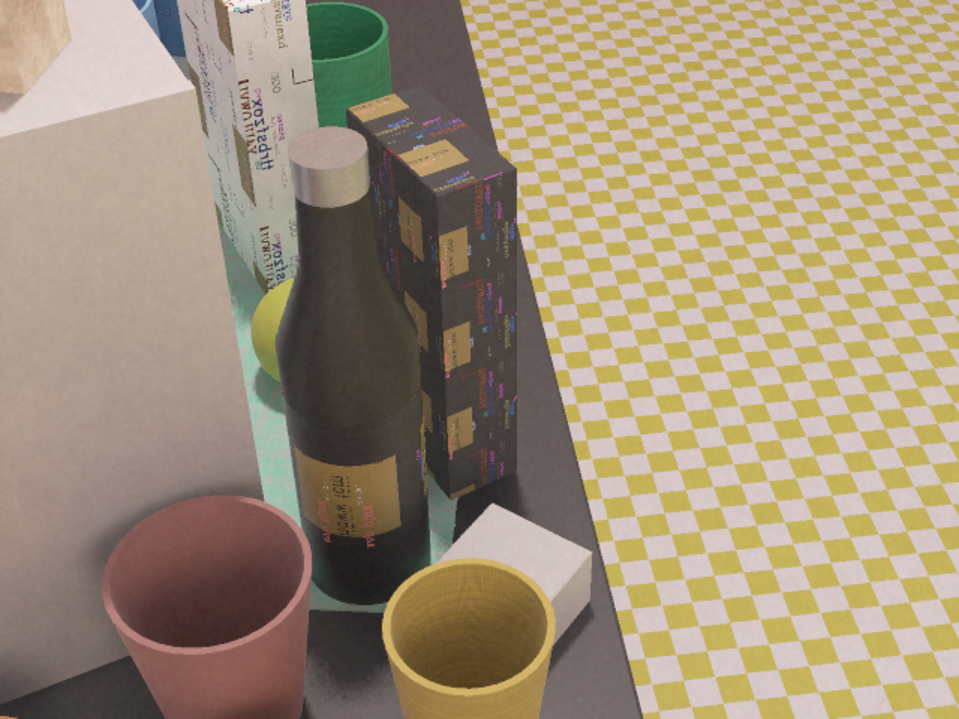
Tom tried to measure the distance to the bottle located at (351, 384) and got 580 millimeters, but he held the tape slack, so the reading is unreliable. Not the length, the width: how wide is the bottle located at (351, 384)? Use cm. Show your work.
Depth ≈ 58.8 cm
Edges: (278, 370), (419, 361)
Span in pixels = sqrt((419 - 278)^2 + (370 - 361)^2) = 141 px
Focal length ≈ 1420 px
Actual span = depth * span in pixels / focal length = 58.8 * 141 / 1420 = 5.8 cm
